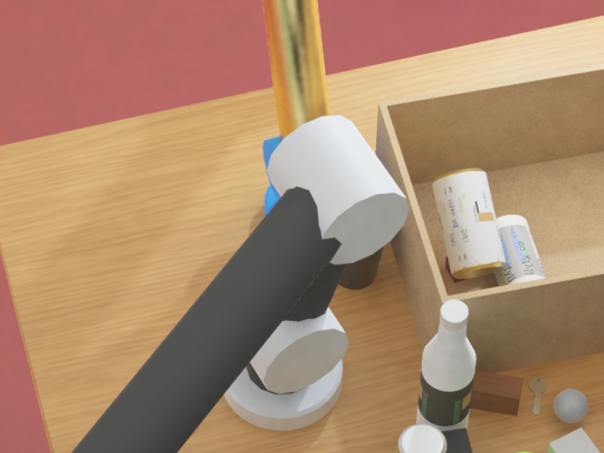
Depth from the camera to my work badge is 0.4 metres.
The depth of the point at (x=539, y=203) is 2.77 metres.
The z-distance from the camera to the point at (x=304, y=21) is 2.52 metres.
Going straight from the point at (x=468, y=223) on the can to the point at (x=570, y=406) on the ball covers 0.25 metres.
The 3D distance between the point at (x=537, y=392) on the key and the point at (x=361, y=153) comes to 0.44 metres.
